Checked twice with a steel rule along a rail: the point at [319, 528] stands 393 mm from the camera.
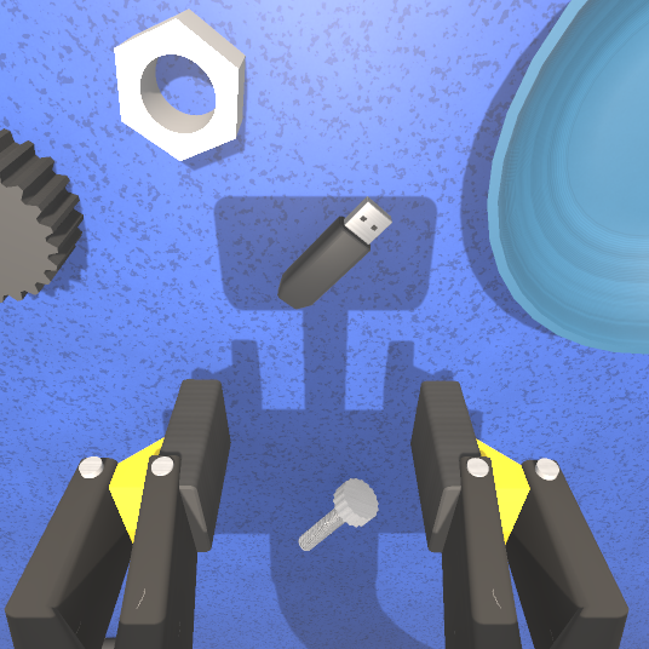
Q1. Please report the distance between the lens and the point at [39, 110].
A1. 212 mm

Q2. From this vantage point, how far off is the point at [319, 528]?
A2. 393 mm

